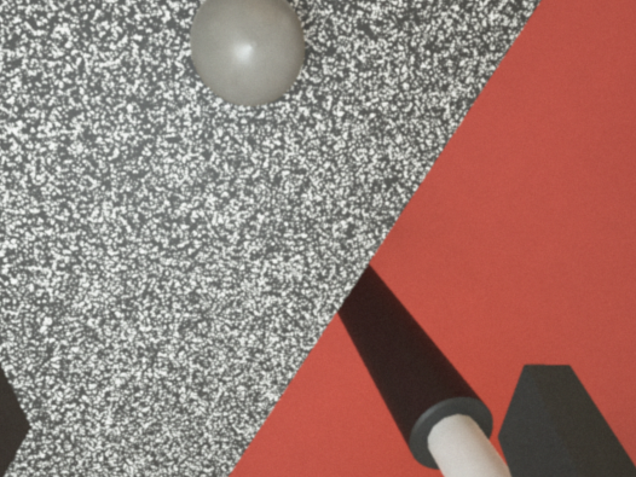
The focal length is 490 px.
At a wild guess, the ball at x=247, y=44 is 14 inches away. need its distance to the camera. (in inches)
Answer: about 11 inches
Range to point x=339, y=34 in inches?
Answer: about 14 inches
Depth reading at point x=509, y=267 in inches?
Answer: about 57 inches
